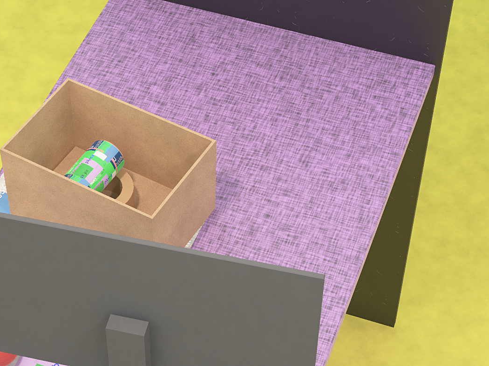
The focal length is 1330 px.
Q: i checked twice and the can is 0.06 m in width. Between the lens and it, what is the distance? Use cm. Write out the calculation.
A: Physical size ≈ 6.0 cm, as given
Opposite edges: (83, 155), (111, 180)
Size in pixels = √((111 - 83)² + (180 - 155)²) = 38 px
Distance = focal length × physical size / size in pixels = 1330 × 6.0 / 38 = 210.0 cm
